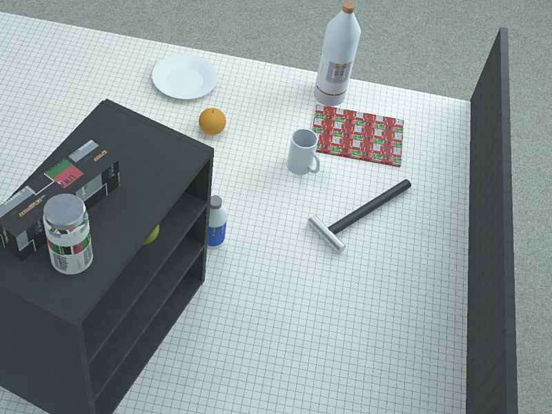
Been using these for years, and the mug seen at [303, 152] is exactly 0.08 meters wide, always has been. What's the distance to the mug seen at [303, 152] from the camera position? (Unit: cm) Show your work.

Physical span = 8.0 cm (from the question)
Edge pixels: (288, 151), (314, 151)
Apparent span = 314 − 288 = 26 px
Focal length ≈ 820 px
Depth = focal length × physical span ÷ apparent span = 820 × 8.0 ÷ 26 = 252.3 cm
